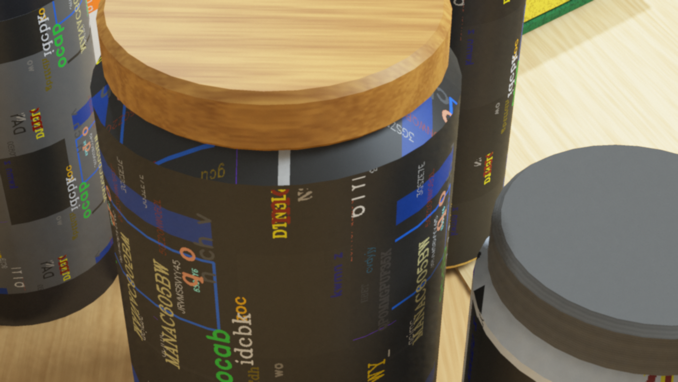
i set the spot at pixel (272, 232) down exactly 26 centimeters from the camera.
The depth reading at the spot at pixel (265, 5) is 27 centimeters.
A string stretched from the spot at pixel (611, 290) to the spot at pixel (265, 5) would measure 10 centimeters.
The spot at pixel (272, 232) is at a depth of 26 centimeters.
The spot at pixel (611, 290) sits 26 centimeters from the camera.
